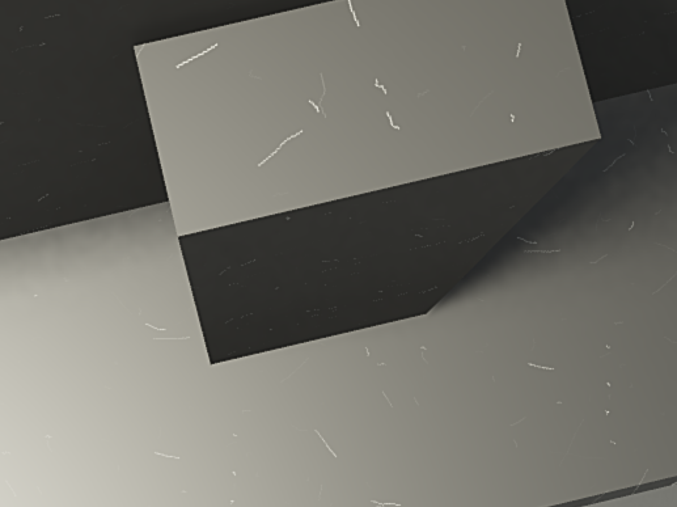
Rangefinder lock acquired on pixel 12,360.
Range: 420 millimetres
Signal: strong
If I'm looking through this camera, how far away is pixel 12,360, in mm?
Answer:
420
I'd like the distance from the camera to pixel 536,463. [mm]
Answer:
422
